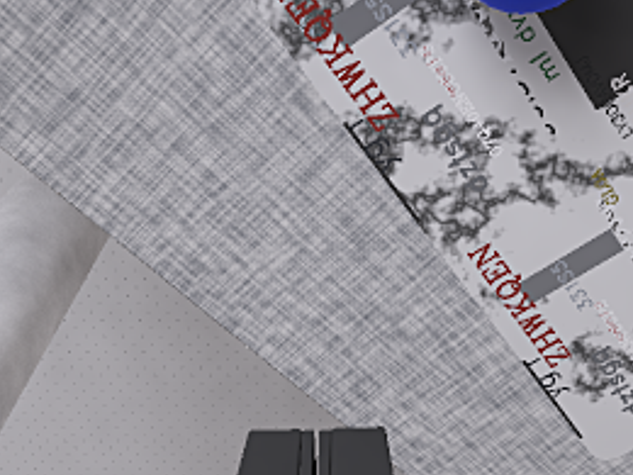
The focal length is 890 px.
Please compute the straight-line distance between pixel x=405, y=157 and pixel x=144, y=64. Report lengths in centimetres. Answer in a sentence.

The direct distance between pixel x=405, y=157 and pixel x=144, y=64 works out to 13.8 centimetres.

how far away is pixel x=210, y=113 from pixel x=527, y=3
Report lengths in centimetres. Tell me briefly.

Straight-line distance, pixel x=527, y=3 to pixel x=210, y=113: 16.8 centimetres.

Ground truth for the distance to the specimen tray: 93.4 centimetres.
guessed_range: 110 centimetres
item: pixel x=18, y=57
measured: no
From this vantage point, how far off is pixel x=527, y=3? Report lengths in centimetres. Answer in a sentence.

The distance from the camera to pixel x=527, y=3 is 36.7 centimetres.

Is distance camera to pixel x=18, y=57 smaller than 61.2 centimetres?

yes

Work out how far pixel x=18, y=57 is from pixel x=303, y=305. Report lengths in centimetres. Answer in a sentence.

Going straight from pixel x=18, y=57 to pixel x=303, y=305 covers 19.6 centimetres.

